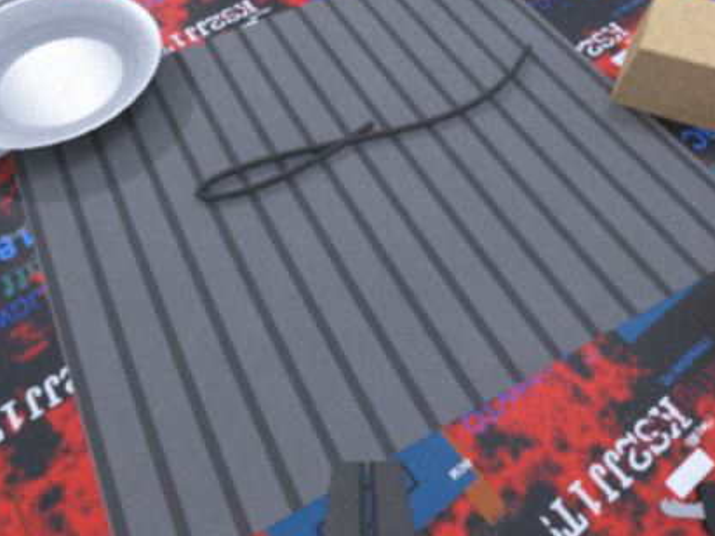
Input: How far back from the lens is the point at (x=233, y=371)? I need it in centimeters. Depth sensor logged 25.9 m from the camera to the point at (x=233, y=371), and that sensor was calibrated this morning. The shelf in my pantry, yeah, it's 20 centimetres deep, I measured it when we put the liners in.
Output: I think there's been a mix-up: it looks like 25.9 centimetres, not 25.9 m.
